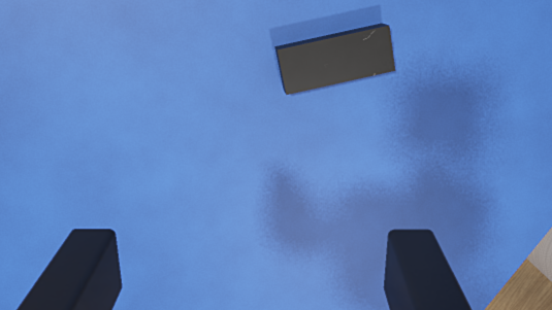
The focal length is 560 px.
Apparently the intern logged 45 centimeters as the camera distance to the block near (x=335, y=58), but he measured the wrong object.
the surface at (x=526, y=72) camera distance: 32.3 centimeters
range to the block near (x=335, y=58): 29.5 centimeters
